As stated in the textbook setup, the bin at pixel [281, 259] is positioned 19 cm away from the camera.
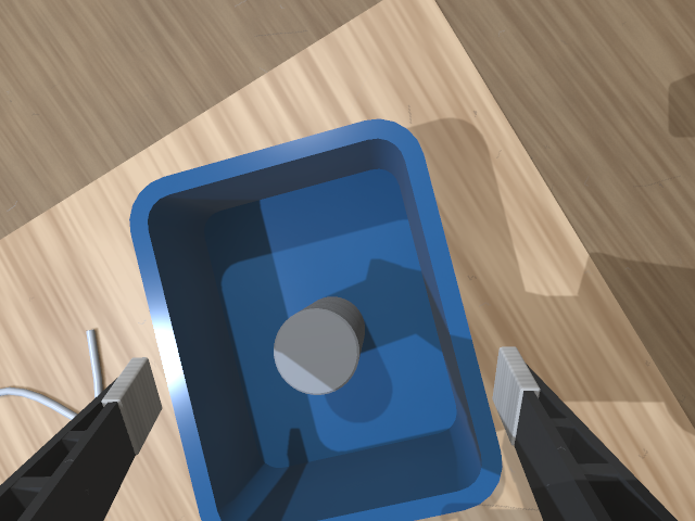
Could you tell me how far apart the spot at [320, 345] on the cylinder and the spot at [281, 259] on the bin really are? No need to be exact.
Around 6 cm.
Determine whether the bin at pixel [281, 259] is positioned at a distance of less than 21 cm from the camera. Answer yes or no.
Yes.
